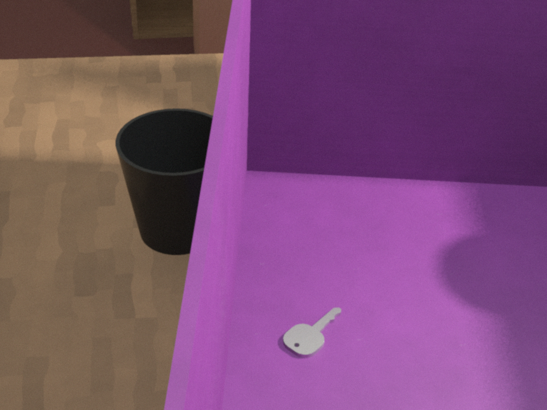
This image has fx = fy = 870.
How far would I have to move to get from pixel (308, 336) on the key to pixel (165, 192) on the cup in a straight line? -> 15 centimetres
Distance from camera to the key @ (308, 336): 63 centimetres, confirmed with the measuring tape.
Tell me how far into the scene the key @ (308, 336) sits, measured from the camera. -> 63 centimetres
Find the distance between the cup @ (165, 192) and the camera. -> 65 centimetres
